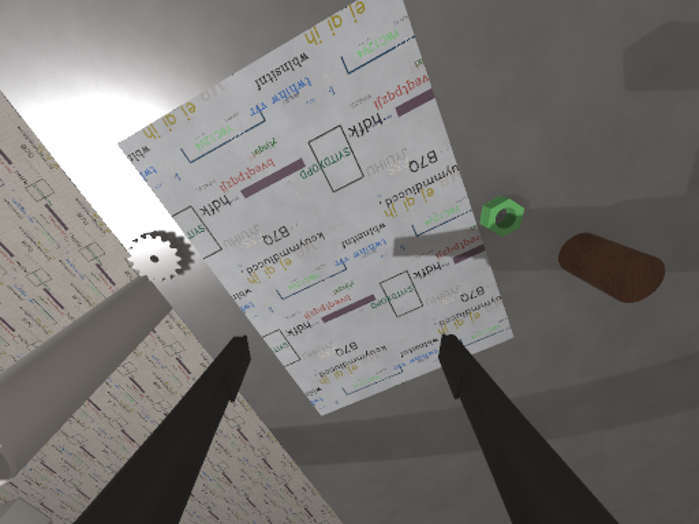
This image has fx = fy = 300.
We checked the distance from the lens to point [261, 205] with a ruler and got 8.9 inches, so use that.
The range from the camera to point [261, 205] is 8.9 inches.
